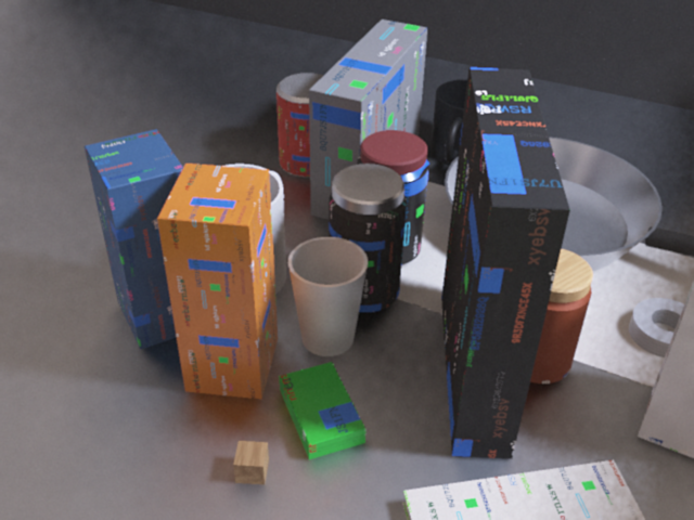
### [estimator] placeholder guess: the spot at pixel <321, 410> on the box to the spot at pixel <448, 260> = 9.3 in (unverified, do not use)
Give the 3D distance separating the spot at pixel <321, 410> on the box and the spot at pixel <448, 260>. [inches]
7.7 in

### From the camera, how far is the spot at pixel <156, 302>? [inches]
29.2 in

